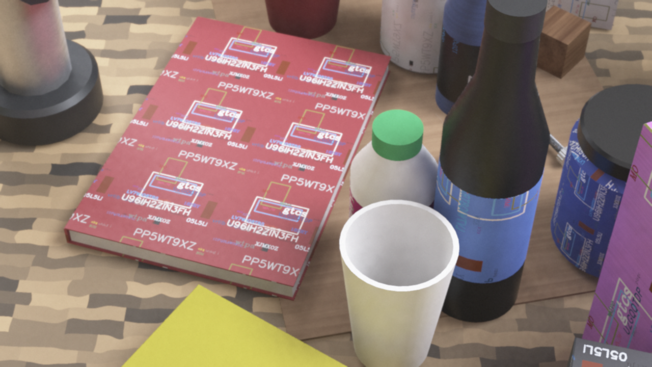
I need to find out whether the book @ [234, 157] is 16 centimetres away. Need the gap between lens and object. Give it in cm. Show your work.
Physical size ≈ 16.2 cm
Edge pixels: (138, 111), (338, 195)
Apparent size = √((338 - 138)² + (195 - 111)²) = 217 px
Focal length ≈ 1130 px
Depth = focal length · physical size / apparent size = 1130 · 16.2 / 217 = 84.4 cm
